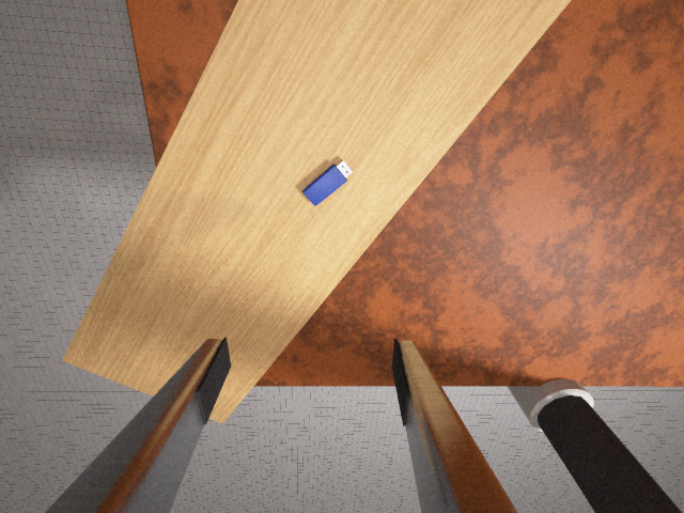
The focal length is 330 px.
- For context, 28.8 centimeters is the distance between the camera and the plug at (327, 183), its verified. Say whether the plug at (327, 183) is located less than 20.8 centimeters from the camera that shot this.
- No.
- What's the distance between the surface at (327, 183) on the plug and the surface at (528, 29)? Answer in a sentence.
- A straight line from the surface at (327, 183) on the plug to the surface at (528, 29) would be 19.5 centimeters long.
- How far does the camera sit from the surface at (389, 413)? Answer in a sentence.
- The distance between the lens and the surface at (389, 413) is 155 centimeters.
